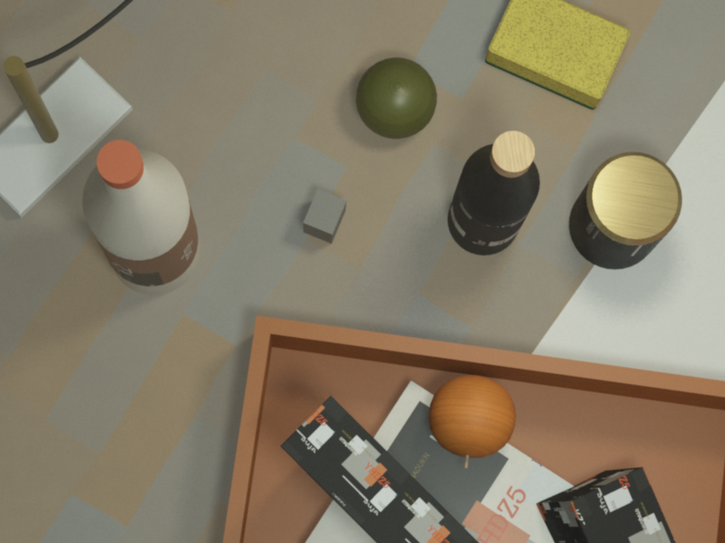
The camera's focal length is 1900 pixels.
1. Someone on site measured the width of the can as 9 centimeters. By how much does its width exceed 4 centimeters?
5 centimeters.
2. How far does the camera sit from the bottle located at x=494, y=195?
176 centimeters.
